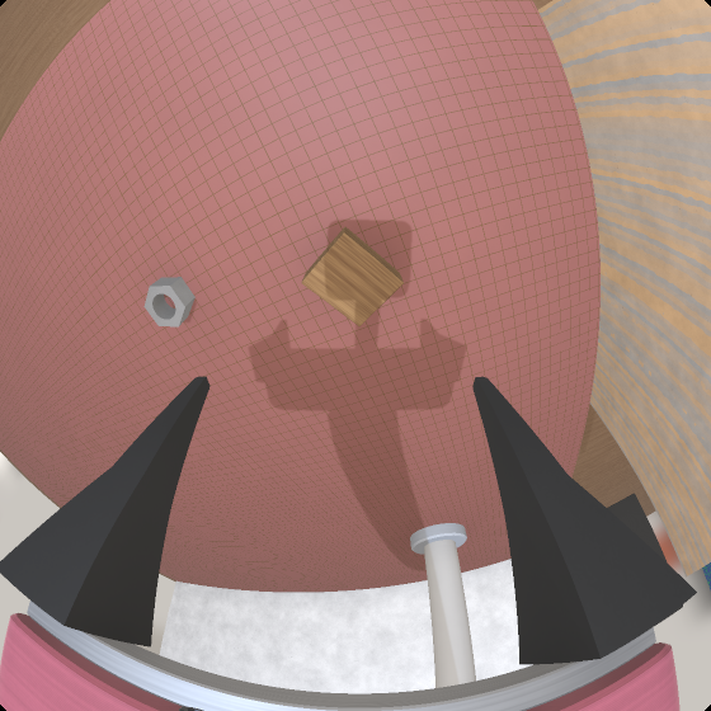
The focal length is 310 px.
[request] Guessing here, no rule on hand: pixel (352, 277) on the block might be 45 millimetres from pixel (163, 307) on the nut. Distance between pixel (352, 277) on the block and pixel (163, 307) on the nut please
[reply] 144 millimetres
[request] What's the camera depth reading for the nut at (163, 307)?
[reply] 200 millimetres
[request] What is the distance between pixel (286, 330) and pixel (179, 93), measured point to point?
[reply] 186 millimetres
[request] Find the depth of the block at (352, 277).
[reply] 177 millimetres
